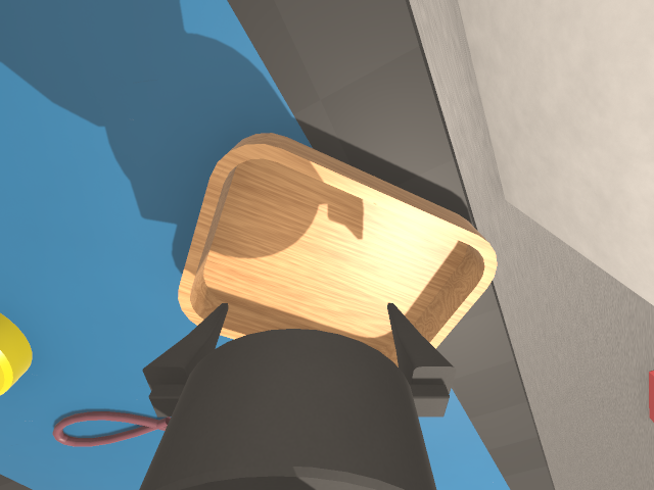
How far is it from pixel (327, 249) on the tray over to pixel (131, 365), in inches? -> 7.1 inches
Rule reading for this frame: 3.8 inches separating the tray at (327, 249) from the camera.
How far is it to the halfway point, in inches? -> 1.9 inches
